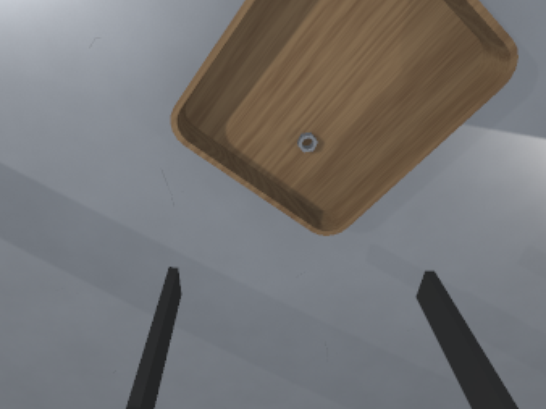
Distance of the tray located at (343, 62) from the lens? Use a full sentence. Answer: In camera coordinates, the tray located at (343, 62) has a depth of 18 cm.
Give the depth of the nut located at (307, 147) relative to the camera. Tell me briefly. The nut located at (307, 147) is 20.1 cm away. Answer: The depth of the nut located at (307, 147) is 20.1 cm.
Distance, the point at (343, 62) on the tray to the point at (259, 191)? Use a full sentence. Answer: The distance from the point at (343, 62) on the tray to the point at (259, 191) is 8 cm.
